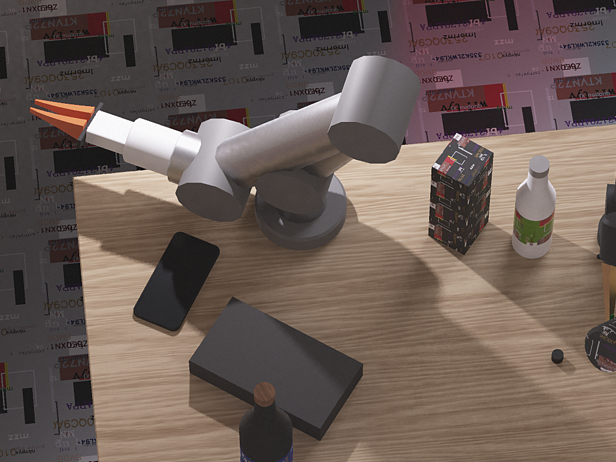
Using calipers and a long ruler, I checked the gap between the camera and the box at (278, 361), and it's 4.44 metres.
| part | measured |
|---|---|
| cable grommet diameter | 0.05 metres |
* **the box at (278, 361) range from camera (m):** 4.44
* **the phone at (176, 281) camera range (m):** 4.53
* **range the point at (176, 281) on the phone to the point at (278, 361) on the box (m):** 0.18
